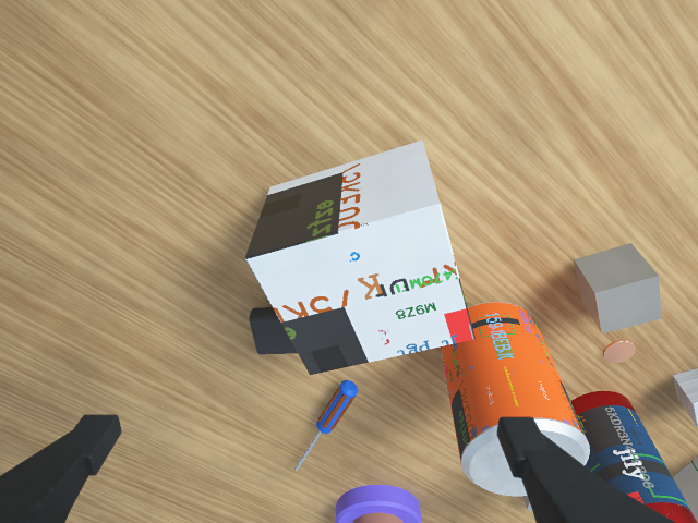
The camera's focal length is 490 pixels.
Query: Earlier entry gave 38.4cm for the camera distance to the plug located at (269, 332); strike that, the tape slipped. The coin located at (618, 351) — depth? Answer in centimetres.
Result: Maybe 37.8cm.
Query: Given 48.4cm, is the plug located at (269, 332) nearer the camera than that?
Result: Yes.
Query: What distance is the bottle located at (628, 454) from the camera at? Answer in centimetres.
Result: Estimated at 35.9cm.
